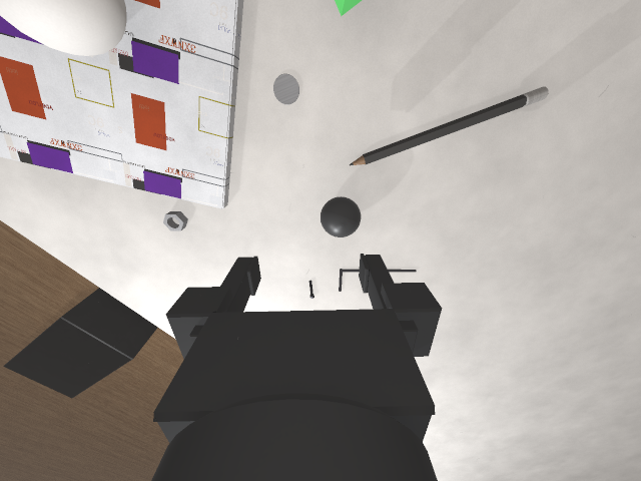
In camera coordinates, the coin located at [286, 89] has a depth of 0.16 meters.
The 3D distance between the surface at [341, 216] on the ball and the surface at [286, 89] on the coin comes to 0.1 meters.
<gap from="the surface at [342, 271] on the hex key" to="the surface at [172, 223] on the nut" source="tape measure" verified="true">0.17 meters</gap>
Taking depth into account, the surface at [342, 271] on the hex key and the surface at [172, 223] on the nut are 0.17 meters apart.
